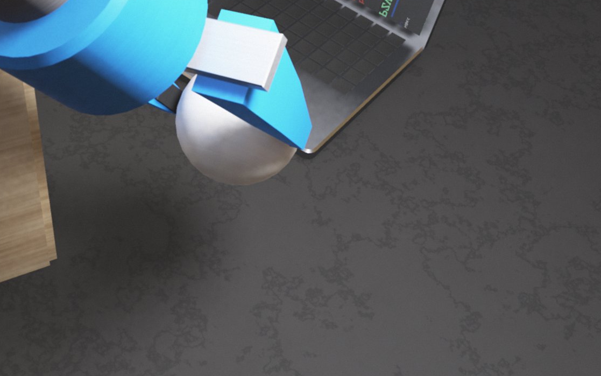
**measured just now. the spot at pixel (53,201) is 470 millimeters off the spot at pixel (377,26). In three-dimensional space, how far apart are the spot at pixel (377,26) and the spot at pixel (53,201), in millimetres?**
470 millimeters

